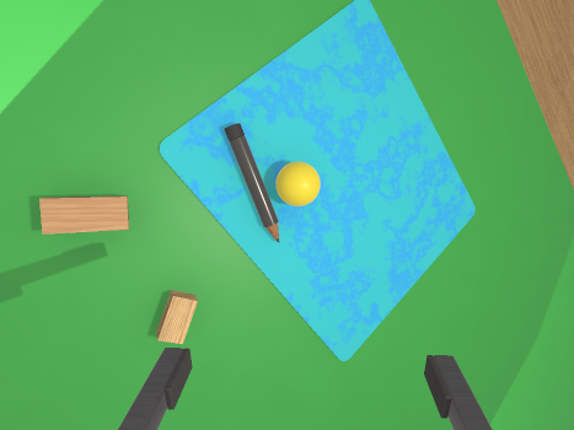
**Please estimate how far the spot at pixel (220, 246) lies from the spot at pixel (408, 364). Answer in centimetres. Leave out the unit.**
34.6

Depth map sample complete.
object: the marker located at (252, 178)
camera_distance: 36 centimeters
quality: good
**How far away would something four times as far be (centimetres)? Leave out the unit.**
144

